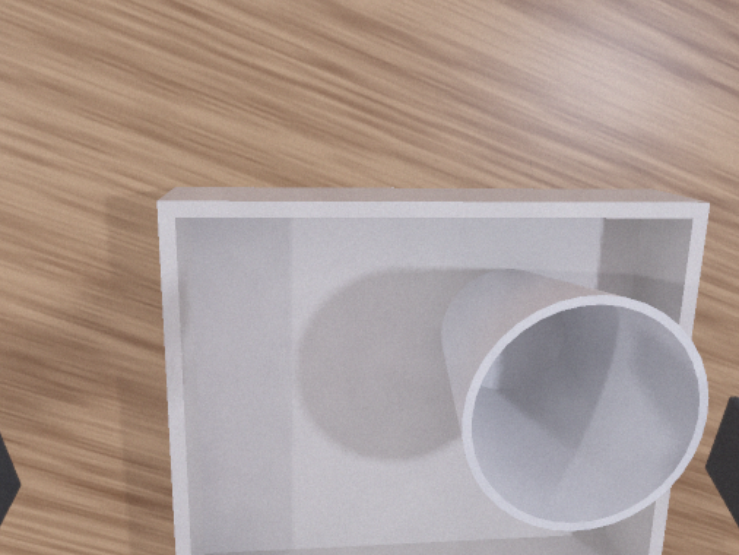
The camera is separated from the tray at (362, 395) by 30.4 centimeters.
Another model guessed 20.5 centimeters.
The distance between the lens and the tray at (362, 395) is 30.4 centimeters.
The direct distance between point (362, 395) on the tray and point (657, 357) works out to 12.3 centimeters.
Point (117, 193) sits 27.4 centimeters from the camera.
